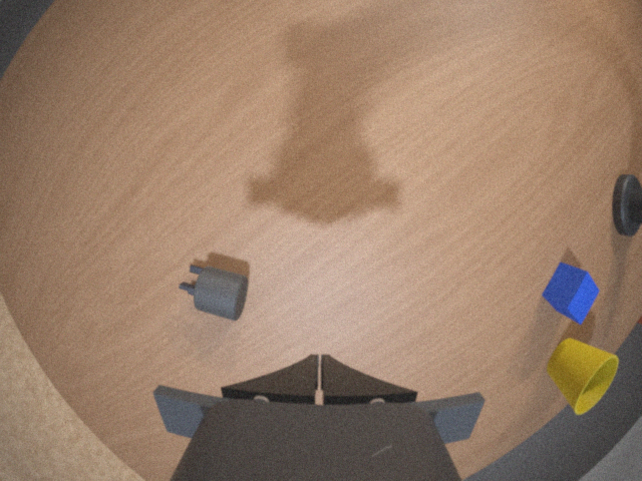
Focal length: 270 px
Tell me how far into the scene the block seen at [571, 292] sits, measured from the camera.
Looks like 199 mm.
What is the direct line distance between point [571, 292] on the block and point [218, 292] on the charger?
That's roughly 345 mm.
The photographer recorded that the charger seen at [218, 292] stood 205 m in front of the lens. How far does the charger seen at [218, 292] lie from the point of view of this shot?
It looks closer to 205 mm, so I'd double-check that 205 m.
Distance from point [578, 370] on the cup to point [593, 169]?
Straight line: 247 mm.
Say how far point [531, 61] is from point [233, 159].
Looks like 342 mm.
